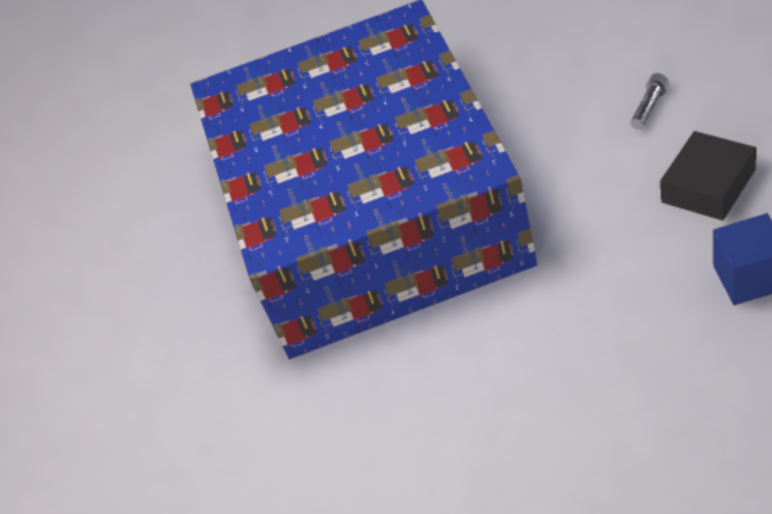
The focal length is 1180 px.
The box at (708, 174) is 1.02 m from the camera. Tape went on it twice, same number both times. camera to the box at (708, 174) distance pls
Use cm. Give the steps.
Depth = 102.0 cm, as given
There's nothing to calculate: the depth is 102.0 cm.
